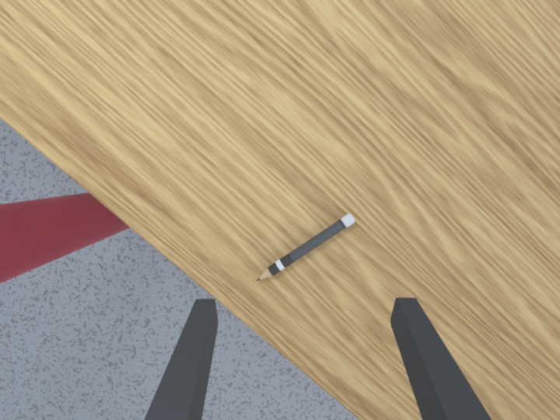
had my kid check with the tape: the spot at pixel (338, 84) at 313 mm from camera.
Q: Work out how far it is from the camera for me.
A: 313 mm.
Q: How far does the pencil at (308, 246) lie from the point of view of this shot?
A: 321 mm.
